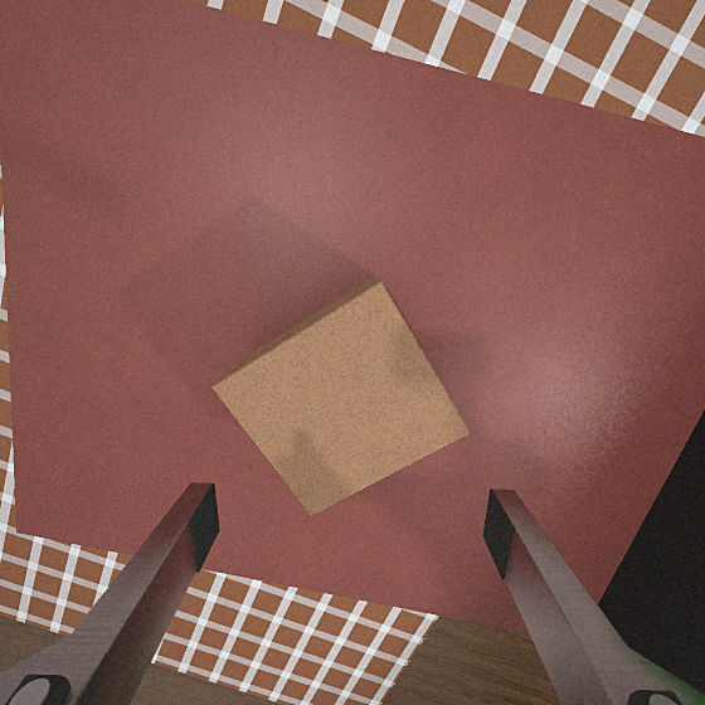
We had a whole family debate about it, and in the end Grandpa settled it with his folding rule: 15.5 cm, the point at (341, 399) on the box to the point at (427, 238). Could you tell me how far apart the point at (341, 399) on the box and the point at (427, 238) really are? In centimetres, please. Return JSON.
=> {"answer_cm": 15.5}
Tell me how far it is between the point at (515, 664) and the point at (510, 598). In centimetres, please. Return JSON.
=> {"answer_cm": 188.7}
